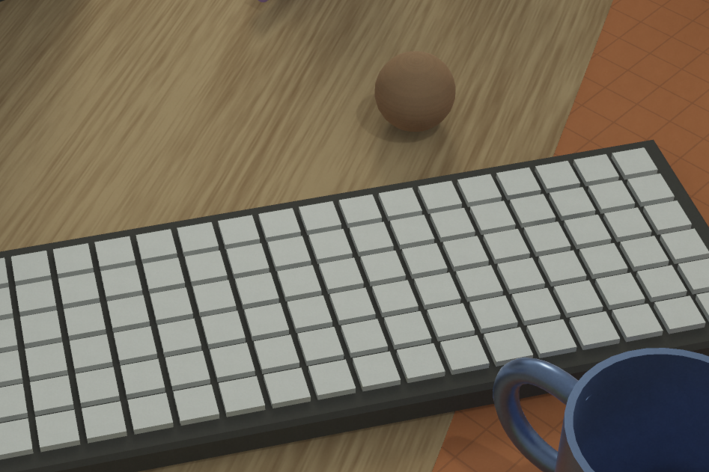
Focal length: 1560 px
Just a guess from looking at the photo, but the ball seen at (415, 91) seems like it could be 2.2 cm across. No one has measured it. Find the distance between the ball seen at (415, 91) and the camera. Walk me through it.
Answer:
True size ~ 3.9 cm
Opposite edges: (386, 63), (443, 119)
Size in pixels = sqrt((443 - 386)**2 + (119 - 63)**2) = 80 px
Distance = focal length * true size / size in pixels = 1560 * 3.9 / 80 = 76.0 cm
